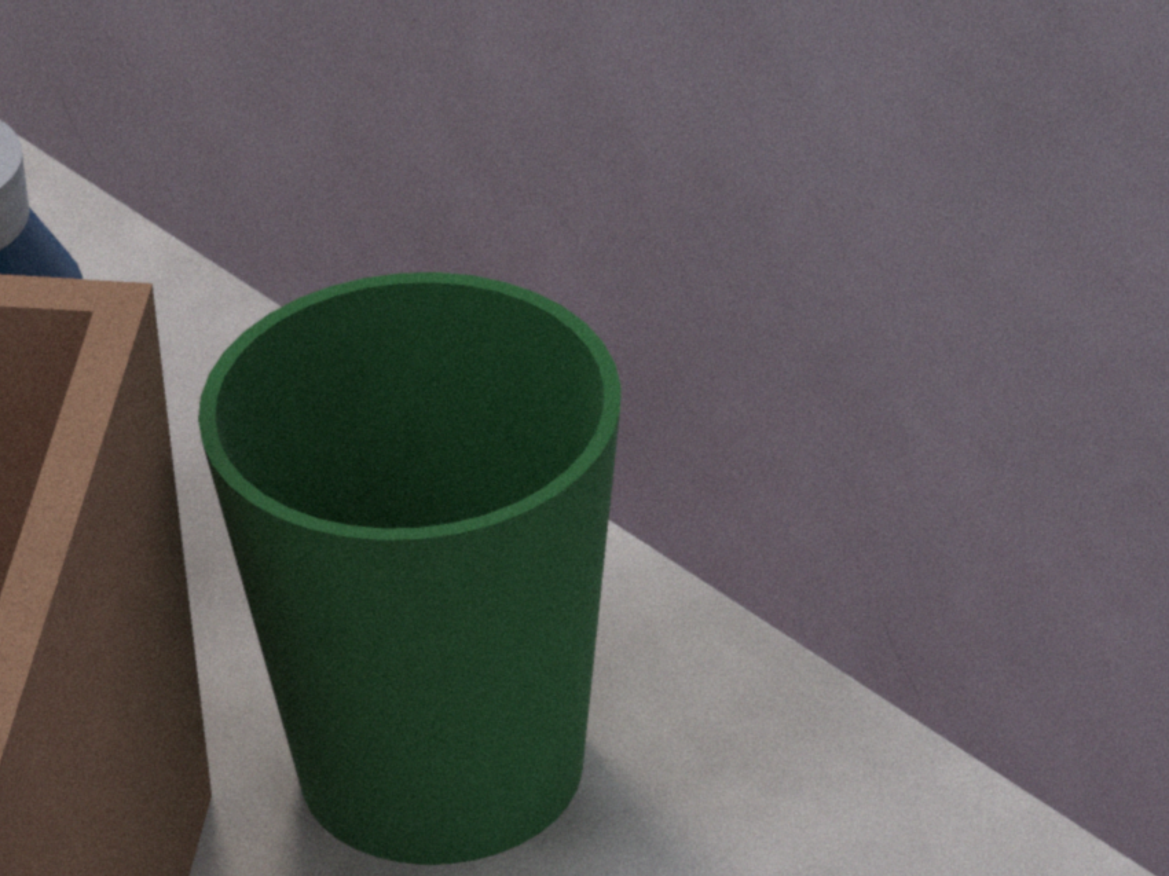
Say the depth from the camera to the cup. Approx. 4 feet
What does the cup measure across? Approx. 0.2 feet
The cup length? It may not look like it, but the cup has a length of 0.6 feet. 0.6 feet
